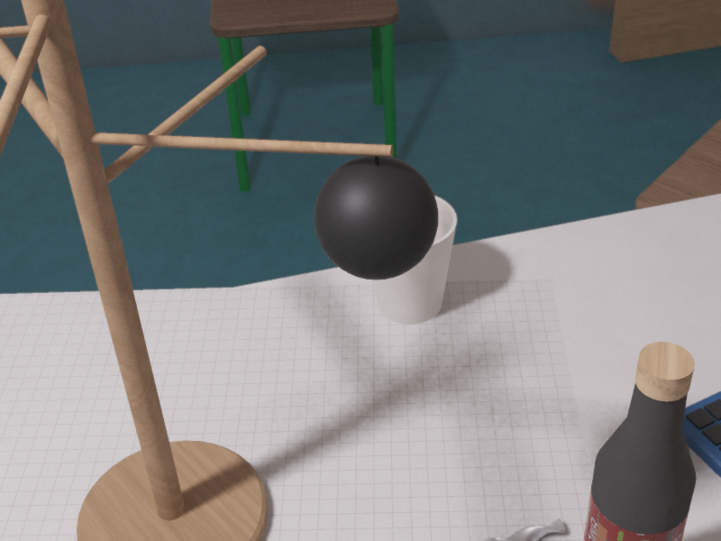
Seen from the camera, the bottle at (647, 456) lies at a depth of 23.7 inches.
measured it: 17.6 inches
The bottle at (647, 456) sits 17.6 inches from the camera.
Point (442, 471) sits 23.9 inches from the camera.
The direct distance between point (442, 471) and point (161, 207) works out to 56.6 inches.
